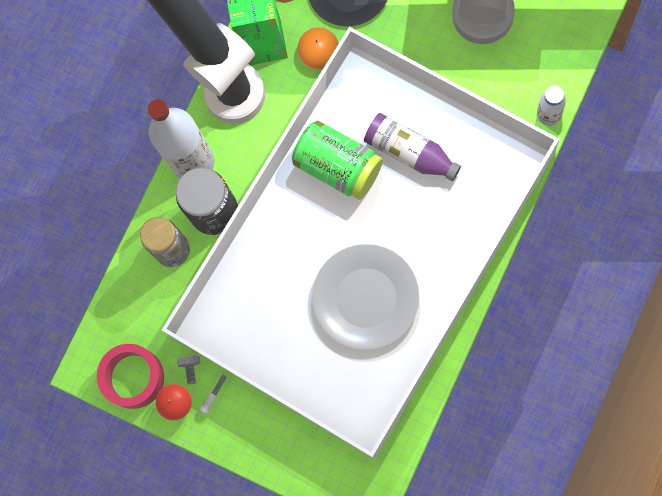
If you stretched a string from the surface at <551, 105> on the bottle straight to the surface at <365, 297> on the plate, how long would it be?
0.44 m.
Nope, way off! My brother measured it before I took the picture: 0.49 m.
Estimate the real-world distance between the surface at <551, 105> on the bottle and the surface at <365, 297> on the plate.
0.49 m.
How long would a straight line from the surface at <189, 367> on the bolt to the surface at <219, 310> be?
0.12 m.
